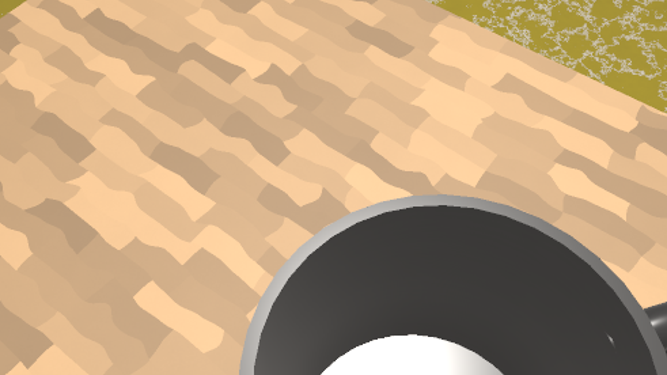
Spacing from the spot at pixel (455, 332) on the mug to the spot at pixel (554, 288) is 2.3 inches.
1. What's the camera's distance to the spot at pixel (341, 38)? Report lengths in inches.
11.8 inches
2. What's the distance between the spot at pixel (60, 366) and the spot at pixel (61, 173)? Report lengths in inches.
3.3 inches
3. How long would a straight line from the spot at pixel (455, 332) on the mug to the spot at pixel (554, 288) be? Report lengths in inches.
2.3 inches
